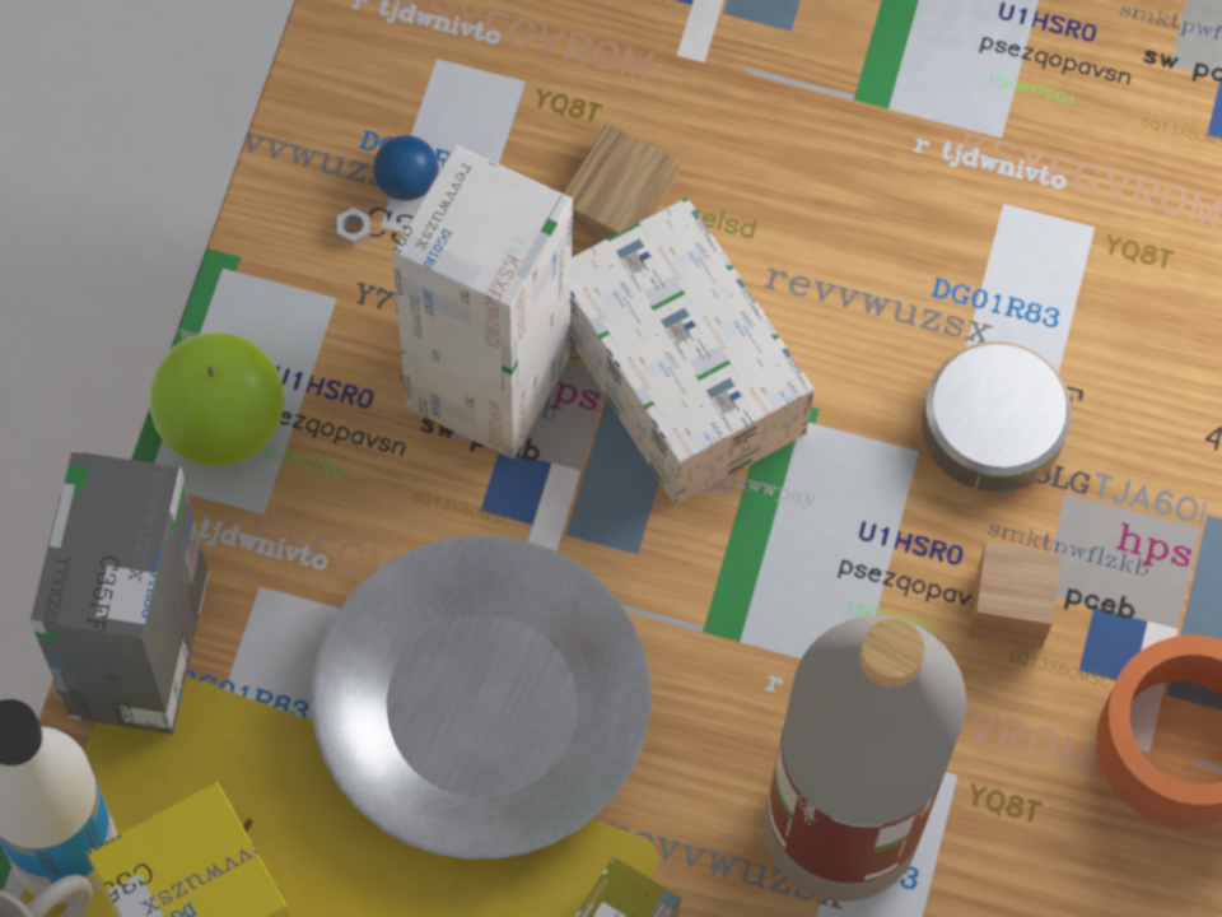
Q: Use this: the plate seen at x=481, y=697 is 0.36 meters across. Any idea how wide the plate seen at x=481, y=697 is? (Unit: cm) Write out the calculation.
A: True size ≈ 36.0 cm (as stated)
No estimate is needed, so the answer is 36.0 cm.
